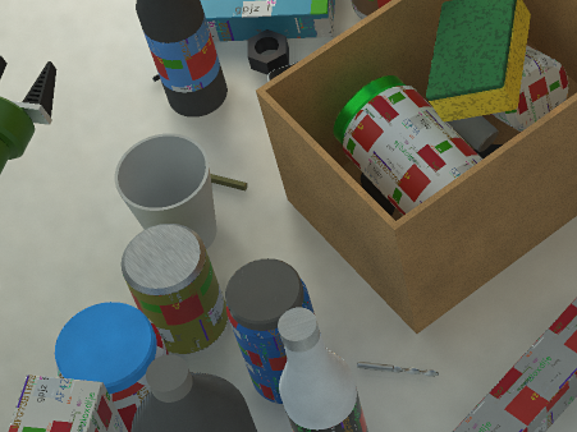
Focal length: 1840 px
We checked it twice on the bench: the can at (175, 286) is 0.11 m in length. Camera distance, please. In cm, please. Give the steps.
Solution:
Actual size ~ 11.0 cm (as stated)
Opposite edges: (149, 227), (203, 348)
Apparent size = sqrt((203 - 149)**2 + (348 - 227)**2) = 133 px
Distance = focal length * actual size / apparent size = 1840 * 11.0 / 133 = 152.2 cm
